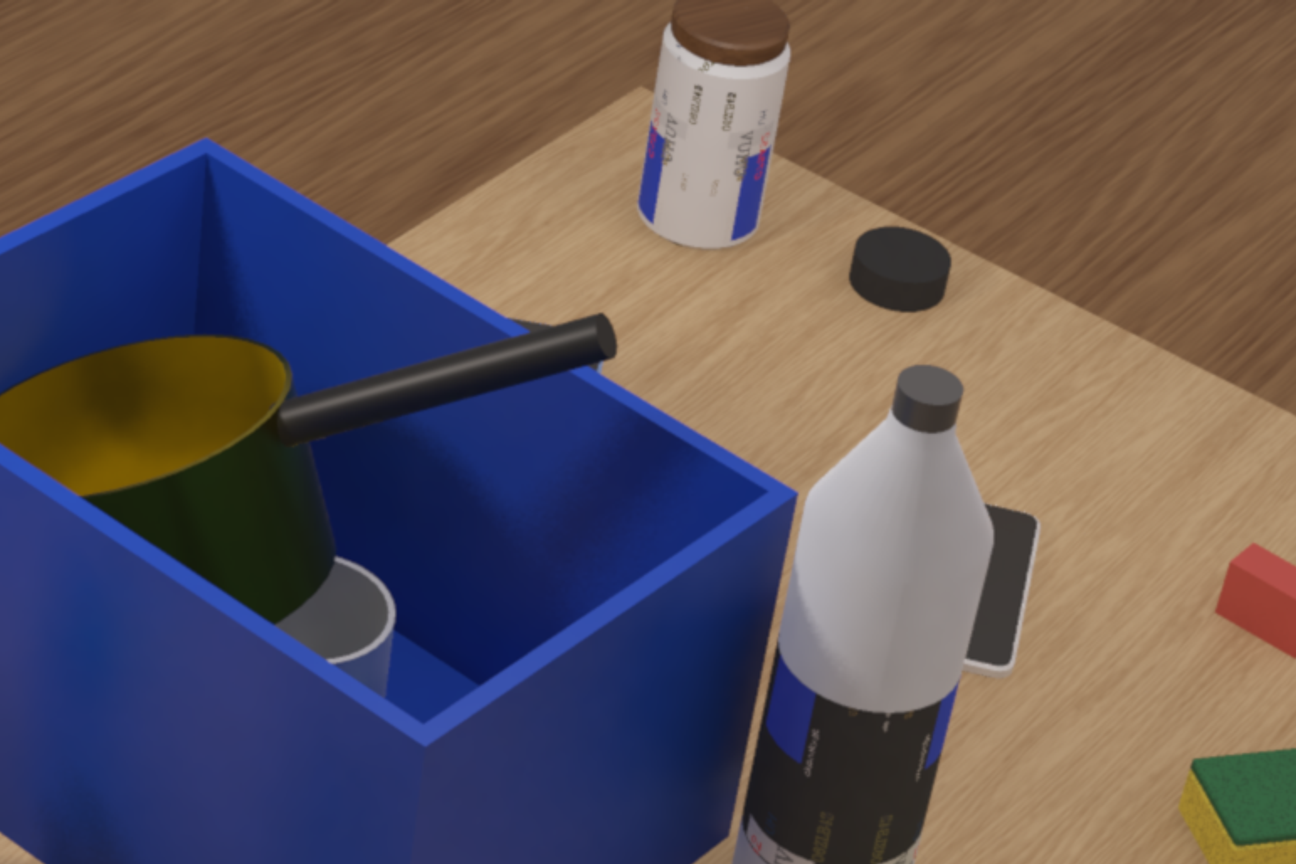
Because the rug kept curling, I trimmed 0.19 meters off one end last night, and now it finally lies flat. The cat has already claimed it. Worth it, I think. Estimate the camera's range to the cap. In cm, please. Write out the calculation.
Physical span ~ 5.8 cm
Endpoints: (853, 260), (947, 278)
Apparent span = sqrt((947 - 853)**2 + (278 - 260)**2) = 96 px
Focal length ~ 3740 px
Depth = focal length * physical span / apparent span = 3740 * 5.8 / 96 = 226.0 cm
